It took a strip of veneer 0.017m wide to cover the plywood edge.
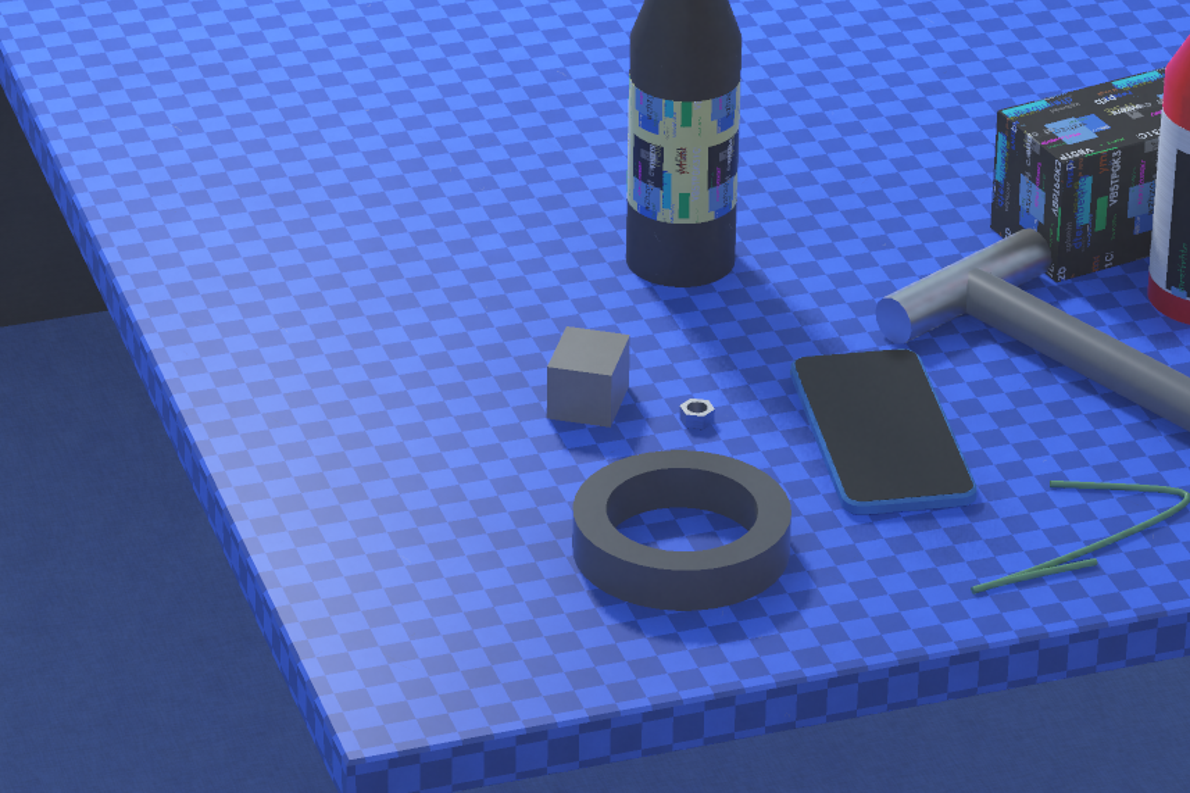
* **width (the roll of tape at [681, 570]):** 0.11m
